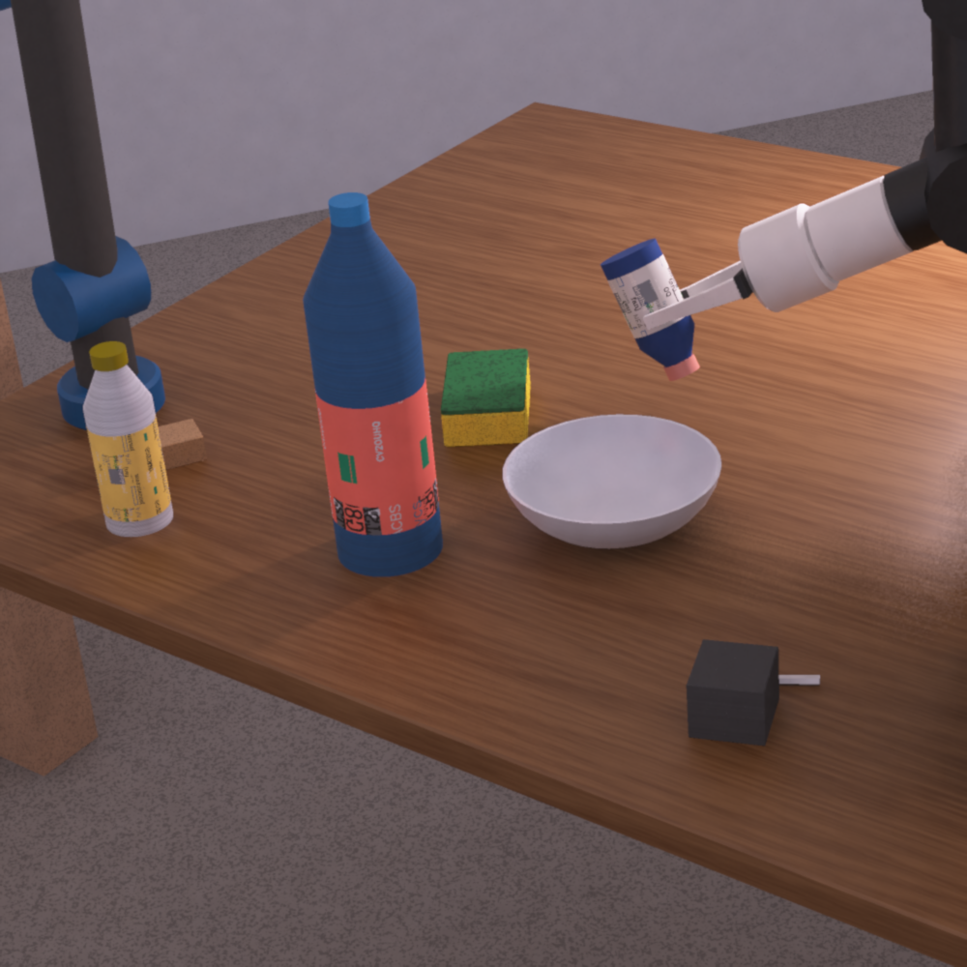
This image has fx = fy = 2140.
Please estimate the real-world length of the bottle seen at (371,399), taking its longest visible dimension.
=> 1 ft
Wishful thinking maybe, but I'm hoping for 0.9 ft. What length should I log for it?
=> 1 ft
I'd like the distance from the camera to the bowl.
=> 6 ft
